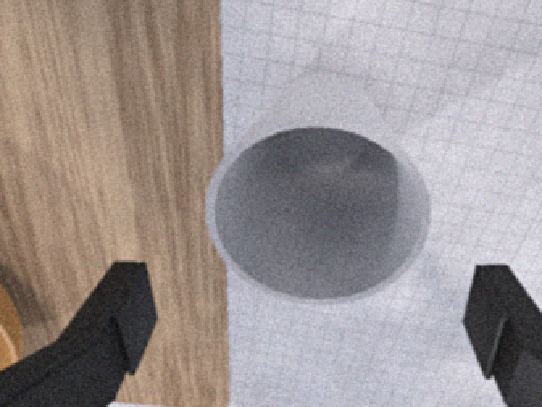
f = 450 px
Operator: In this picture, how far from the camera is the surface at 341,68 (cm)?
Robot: 20.4 cm
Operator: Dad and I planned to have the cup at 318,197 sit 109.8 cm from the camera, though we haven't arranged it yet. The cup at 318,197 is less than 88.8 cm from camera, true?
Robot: Yes
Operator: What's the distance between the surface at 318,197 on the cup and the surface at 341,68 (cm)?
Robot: 6 cm
